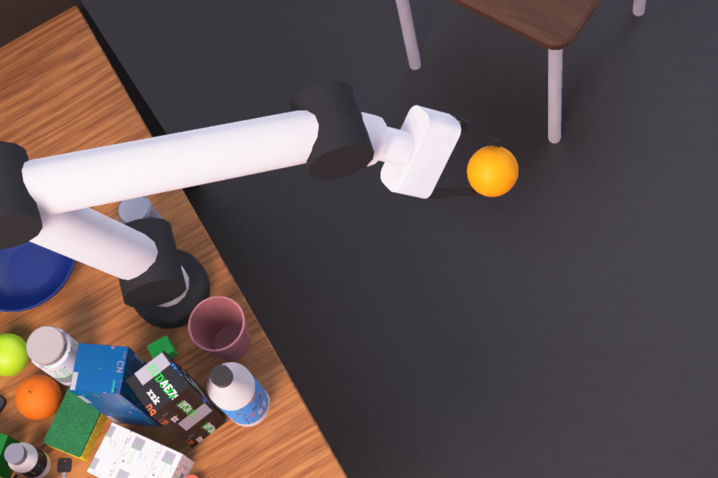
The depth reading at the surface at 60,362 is 1.86 m.
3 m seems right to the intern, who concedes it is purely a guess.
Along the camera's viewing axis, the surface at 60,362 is 1.86 m out.
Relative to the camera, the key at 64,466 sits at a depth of 1.92 m.
